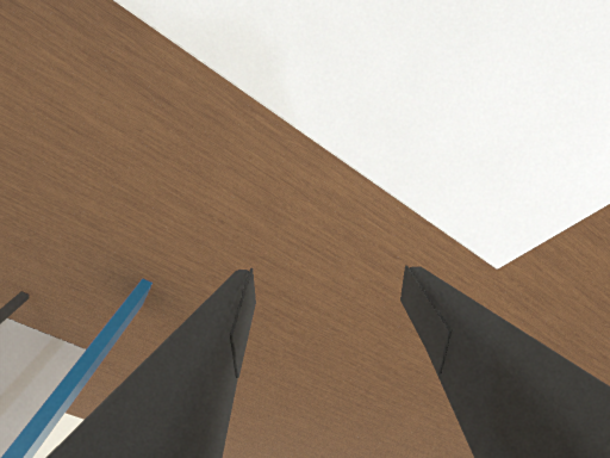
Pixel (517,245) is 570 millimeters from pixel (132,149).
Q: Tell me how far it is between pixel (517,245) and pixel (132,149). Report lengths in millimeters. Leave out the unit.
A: 570
